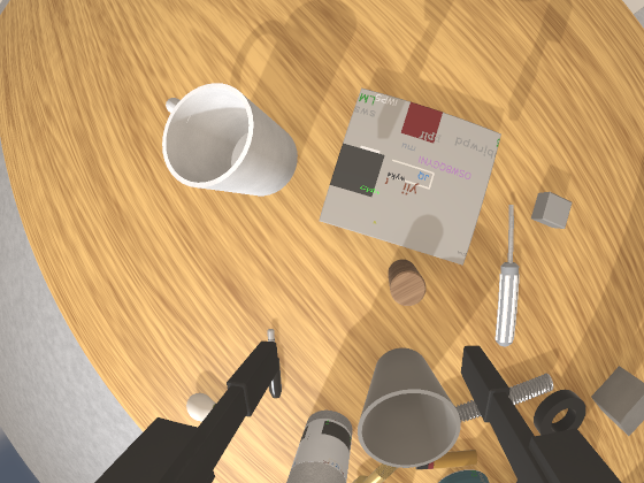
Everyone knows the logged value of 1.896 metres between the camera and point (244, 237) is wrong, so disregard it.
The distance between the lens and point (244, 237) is 0.296 metres.
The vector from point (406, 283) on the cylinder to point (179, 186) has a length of 0.233 metres.
